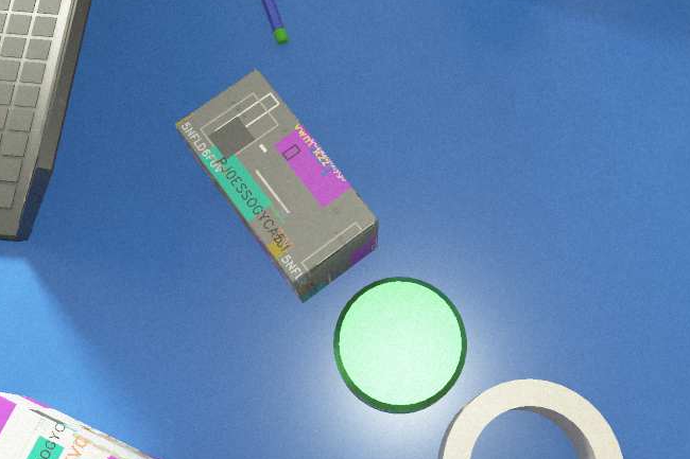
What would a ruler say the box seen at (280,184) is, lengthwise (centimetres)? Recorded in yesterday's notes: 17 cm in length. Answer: 17 cm.
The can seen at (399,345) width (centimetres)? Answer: ~10 cm.
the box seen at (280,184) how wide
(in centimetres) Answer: ~8.1 cm.
